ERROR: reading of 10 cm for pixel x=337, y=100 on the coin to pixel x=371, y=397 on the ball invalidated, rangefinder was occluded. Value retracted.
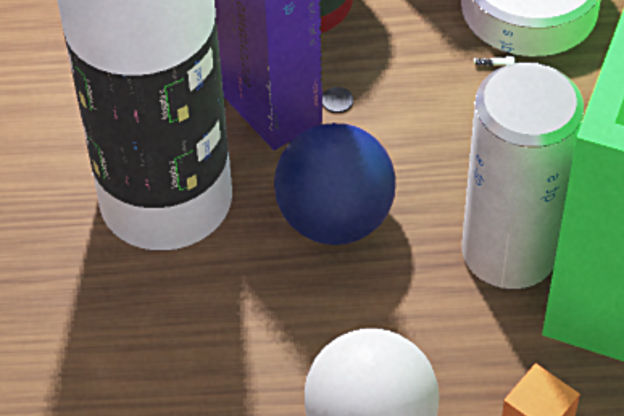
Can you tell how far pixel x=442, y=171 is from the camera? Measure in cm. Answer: Approximately 92.1 cm.
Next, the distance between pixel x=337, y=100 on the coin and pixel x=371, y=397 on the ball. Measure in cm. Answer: Approximately 24.1 cm.
